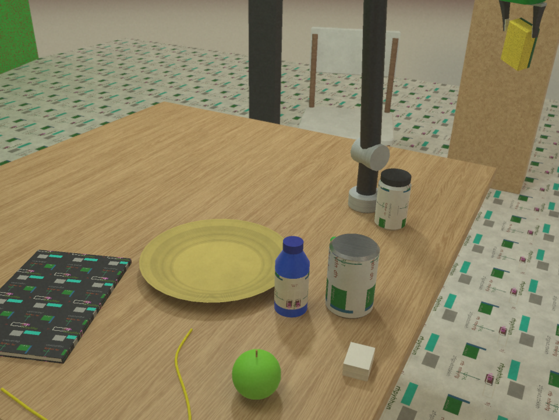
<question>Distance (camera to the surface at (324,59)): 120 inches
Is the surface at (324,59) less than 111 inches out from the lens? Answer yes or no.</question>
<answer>No</answer>
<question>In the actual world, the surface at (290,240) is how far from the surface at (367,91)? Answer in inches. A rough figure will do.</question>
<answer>16 inches</answer>
